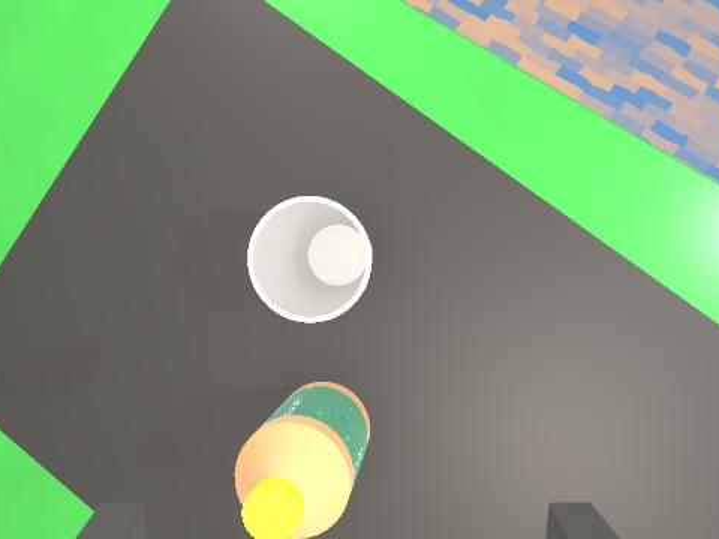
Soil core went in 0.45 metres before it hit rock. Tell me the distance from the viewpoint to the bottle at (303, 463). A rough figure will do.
around 0.34 metres
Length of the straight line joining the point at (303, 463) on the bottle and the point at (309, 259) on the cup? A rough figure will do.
around 0.16 metres
